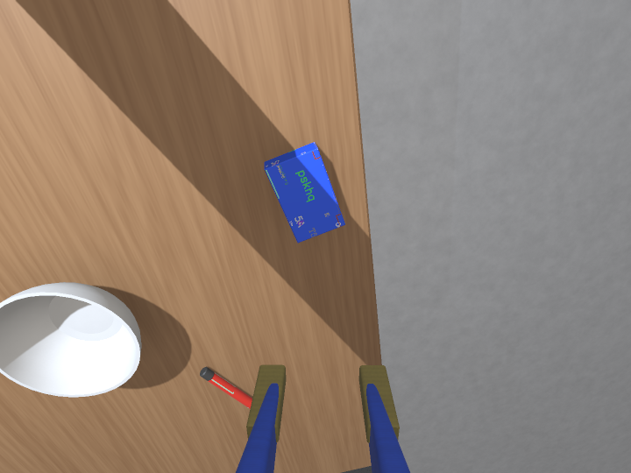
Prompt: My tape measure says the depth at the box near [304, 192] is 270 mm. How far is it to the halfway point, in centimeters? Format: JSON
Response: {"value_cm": 13.5}

